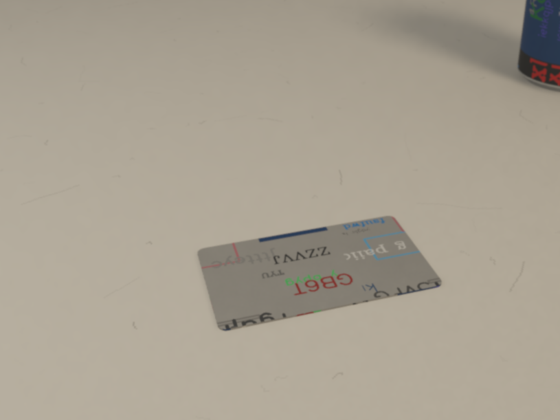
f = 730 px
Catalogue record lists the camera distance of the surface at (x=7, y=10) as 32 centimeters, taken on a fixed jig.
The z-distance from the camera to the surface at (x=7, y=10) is 32 centimeters.
